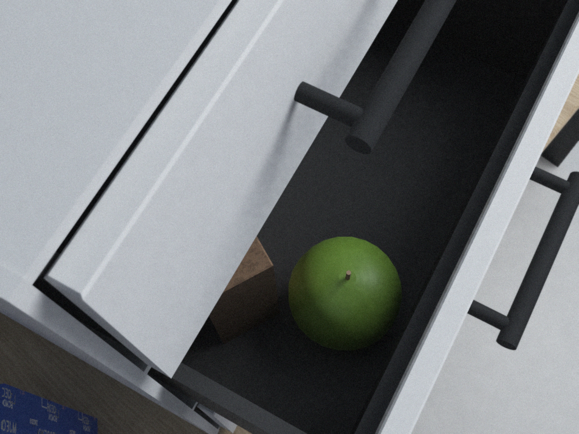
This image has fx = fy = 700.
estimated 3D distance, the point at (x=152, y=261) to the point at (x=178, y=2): 7.4 cm
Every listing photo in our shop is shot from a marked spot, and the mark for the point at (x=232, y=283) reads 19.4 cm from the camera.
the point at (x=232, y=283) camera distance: 19.4 cm
